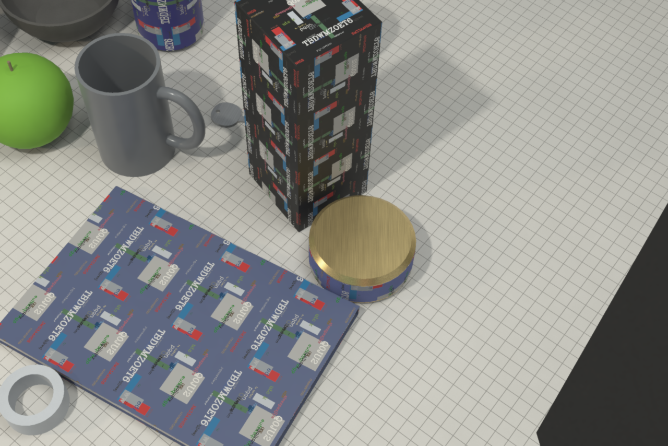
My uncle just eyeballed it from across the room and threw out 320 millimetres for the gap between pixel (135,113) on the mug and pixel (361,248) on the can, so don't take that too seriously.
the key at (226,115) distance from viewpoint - 834 millimetres
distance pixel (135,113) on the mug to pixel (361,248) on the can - 208 millimetres
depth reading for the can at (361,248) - 723 millimetres
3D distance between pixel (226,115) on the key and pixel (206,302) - 196 millimetres
